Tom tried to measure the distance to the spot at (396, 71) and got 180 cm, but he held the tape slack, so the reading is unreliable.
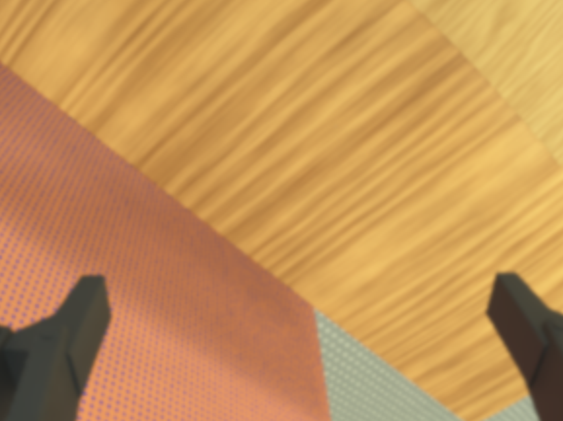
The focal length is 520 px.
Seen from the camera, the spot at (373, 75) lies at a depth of 30 cm.
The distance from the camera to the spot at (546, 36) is 29 cm.
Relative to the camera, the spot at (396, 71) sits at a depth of 30 cm.
